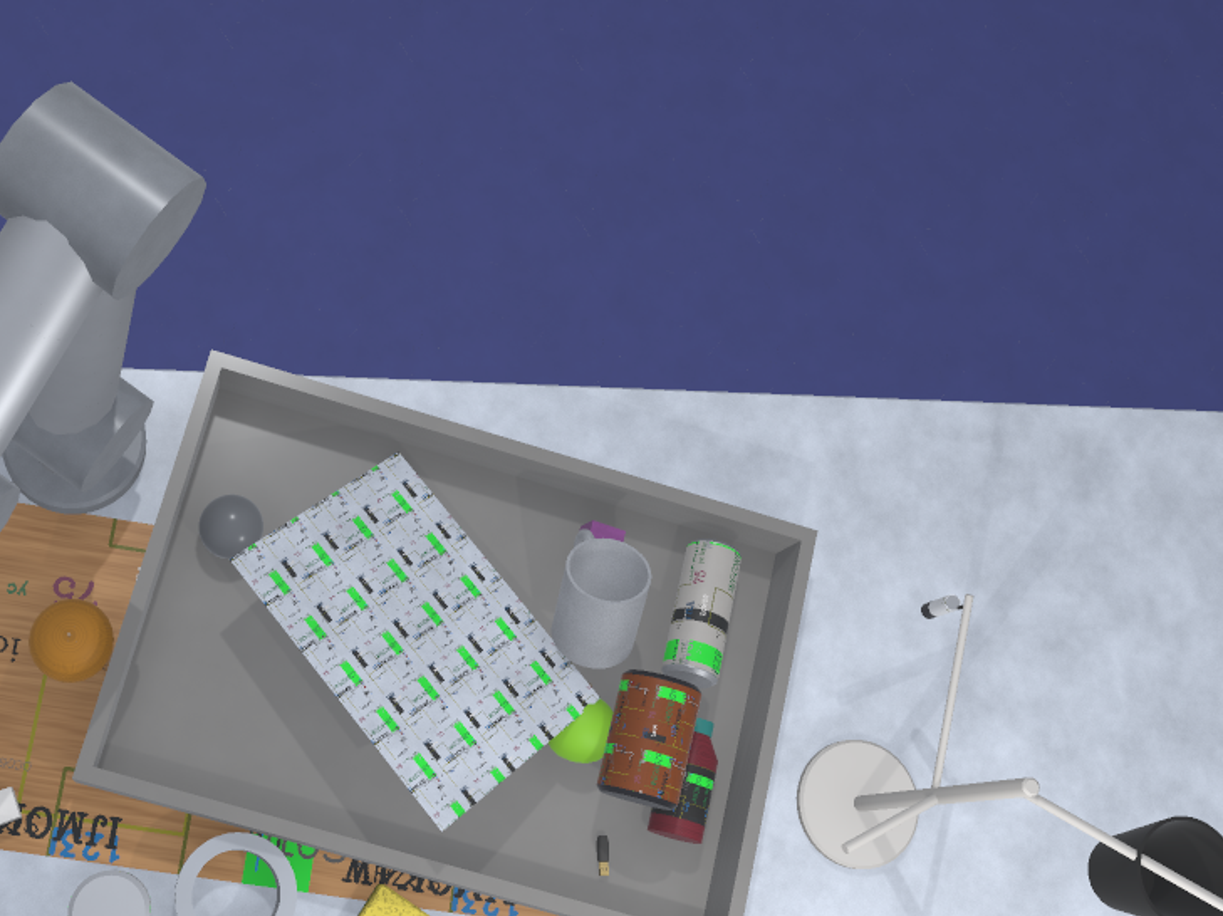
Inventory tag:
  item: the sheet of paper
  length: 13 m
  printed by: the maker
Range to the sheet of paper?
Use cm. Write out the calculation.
13 m can't be right, so I'll go by the picture.
Real size ≈ 29.7 cm
Endpoints: (313, 505), (521, 764)
Size in pixels = √((521 − 313)² + (764 − 505)²) = 332 px
Focal length ≈ 1710 px
Distance = focal length × real size / size in pixels = 1710 × 29.7 / 332 = 153.0 cm
